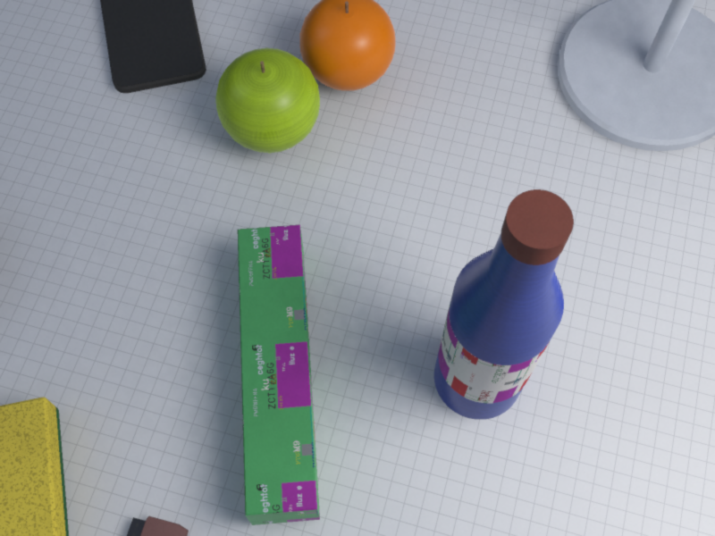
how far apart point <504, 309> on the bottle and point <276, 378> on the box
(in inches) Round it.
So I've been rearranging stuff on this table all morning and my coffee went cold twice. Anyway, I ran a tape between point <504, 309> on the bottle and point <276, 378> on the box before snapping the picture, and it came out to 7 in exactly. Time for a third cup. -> 7 in
